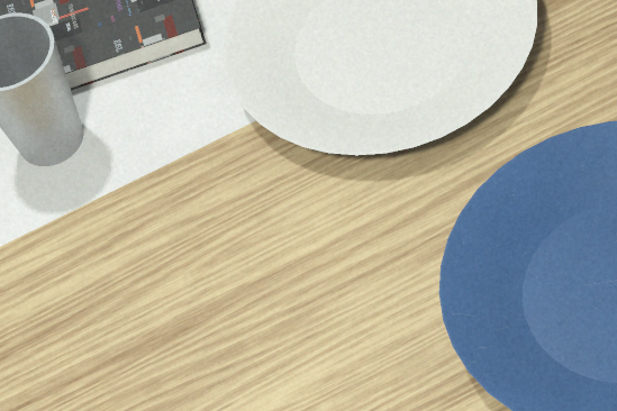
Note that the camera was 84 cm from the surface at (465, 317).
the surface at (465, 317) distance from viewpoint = 84 cm
